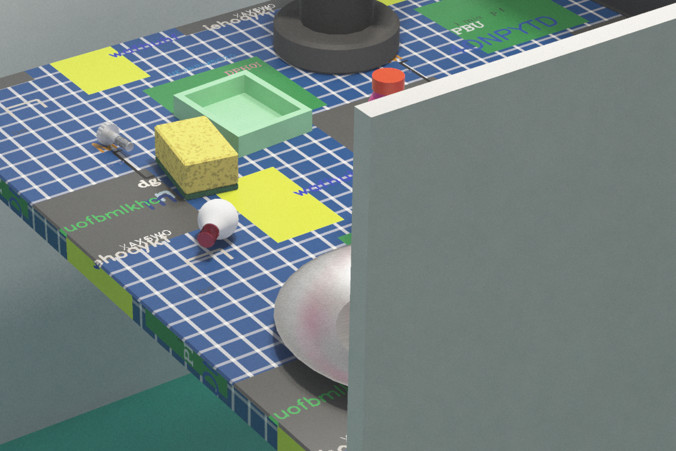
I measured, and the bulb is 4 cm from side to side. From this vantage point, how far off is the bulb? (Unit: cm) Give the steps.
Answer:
Real size = 4.0 cm, as given
Endpoints: (198, 222), (237, 223)
Size in pixels = sqrt((237 - 198)^2 + (223 - 222)^2) = 39 px
Focal length ≈ 2180 px
Depth = focal length * real size / size in pixels = 2180 * 4.0 / 39 = 223.6 cm
